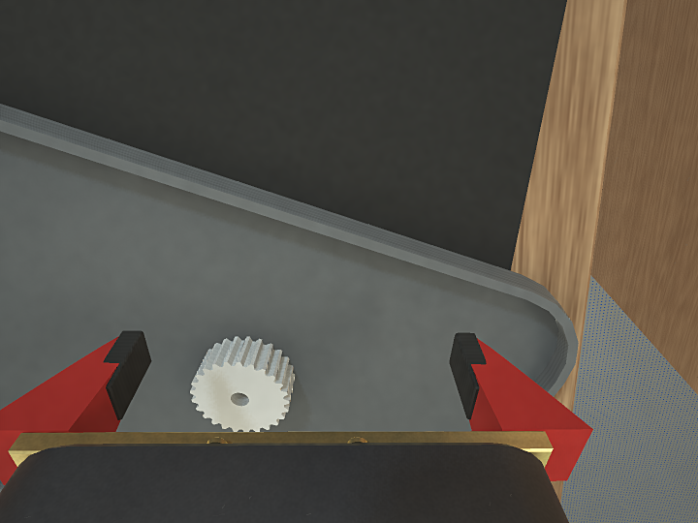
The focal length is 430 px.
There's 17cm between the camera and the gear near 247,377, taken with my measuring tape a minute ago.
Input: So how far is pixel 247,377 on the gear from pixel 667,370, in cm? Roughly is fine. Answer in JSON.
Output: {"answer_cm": 112}
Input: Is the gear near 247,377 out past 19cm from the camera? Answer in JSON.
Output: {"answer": false}
